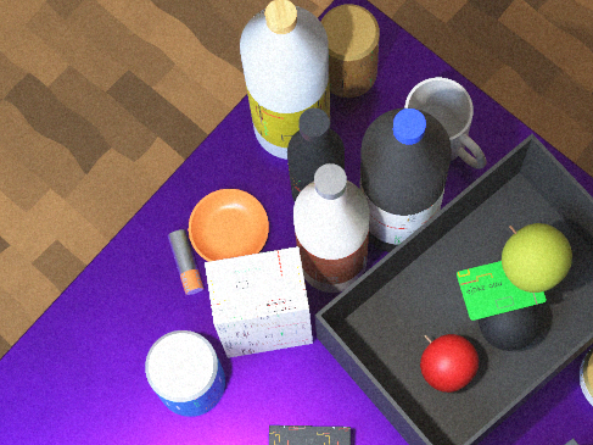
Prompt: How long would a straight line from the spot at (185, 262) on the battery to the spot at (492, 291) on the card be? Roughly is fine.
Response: Straight line: 0.3 m.

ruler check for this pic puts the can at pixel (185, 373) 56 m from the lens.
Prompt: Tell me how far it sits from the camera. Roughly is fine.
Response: About 1.5 m, going by the photo. Is 56 m a typo?

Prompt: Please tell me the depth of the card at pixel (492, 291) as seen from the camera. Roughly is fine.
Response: Maybe 1.6 m.

